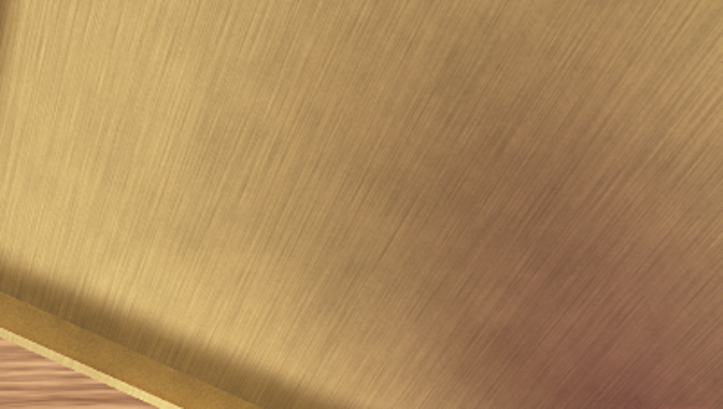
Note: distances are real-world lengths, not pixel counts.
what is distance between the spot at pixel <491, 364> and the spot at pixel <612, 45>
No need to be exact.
Approx. 0.1 metres.
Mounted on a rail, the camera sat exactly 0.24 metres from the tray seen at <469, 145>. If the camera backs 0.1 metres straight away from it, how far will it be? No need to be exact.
0.34 metres.
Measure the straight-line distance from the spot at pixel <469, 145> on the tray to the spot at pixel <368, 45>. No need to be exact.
Approx. 0.03 metres.
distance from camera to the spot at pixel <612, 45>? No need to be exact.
Approx. 0.22 metres.
